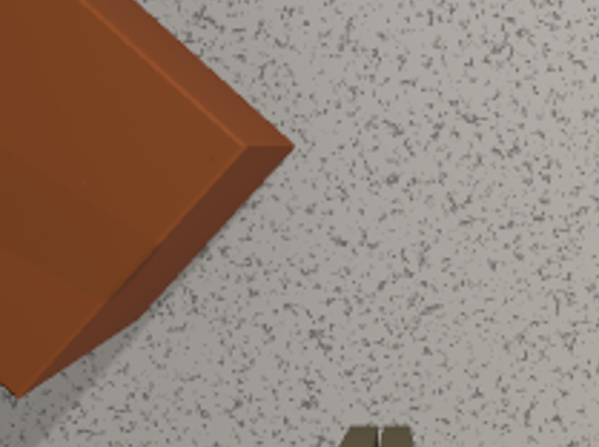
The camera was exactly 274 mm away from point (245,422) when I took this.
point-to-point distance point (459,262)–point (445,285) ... 8 mm
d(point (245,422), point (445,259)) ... 73 mm
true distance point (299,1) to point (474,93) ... 55 mm
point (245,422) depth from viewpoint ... 274 mm
